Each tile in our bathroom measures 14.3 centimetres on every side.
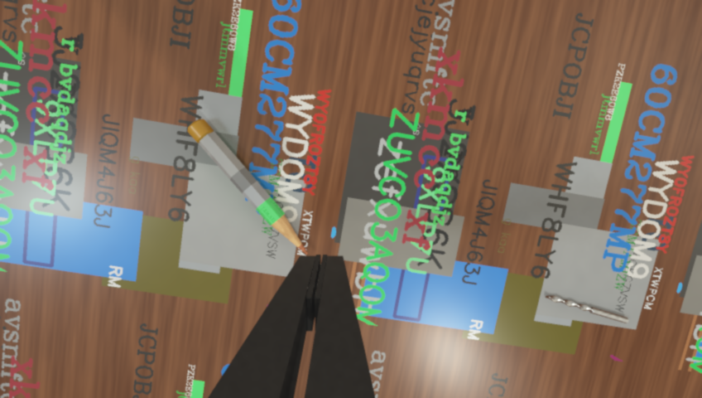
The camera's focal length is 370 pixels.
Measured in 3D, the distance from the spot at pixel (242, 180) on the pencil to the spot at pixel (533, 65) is 17 centimetres.
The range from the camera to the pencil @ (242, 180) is 19.4 centimetres.
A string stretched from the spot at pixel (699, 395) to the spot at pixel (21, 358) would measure 41.4 centimetres.
